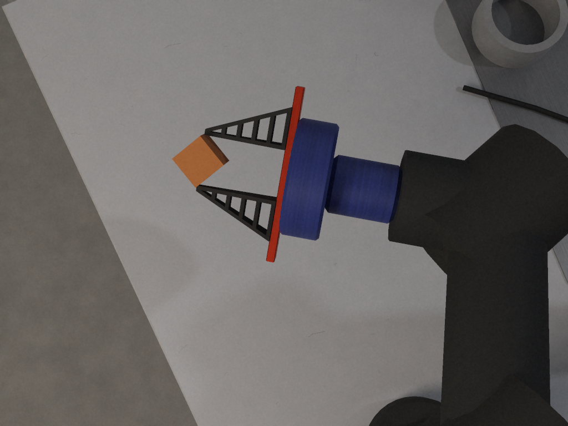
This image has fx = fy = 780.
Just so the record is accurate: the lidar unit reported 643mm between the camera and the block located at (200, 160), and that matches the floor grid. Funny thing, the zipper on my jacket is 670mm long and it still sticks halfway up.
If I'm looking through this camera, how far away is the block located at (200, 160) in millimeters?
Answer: 643mm
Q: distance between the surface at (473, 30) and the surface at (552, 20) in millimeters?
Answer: 103mm
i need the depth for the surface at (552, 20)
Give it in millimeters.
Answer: 1049mm
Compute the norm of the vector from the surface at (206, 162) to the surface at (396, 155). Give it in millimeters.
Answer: 456mm
